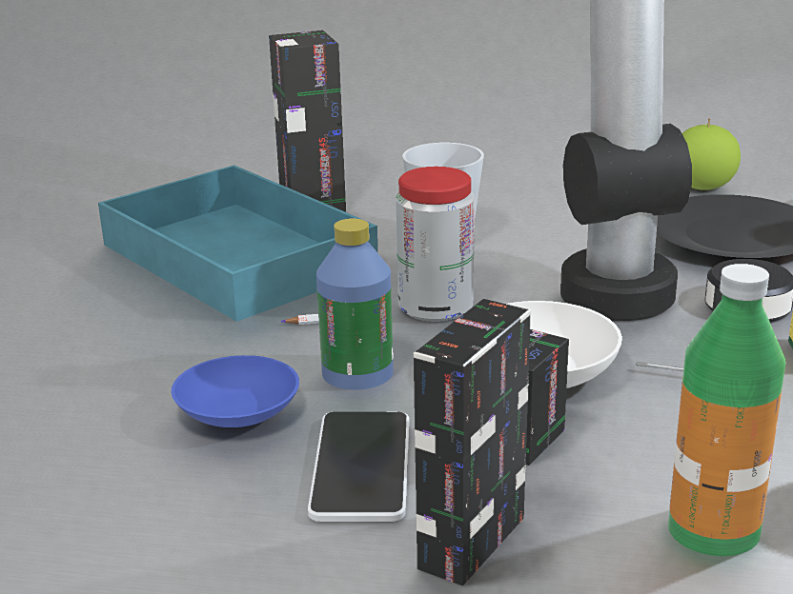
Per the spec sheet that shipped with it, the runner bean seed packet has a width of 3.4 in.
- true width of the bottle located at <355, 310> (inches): 2.5
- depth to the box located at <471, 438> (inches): 31.7
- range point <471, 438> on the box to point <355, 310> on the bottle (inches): 11.3
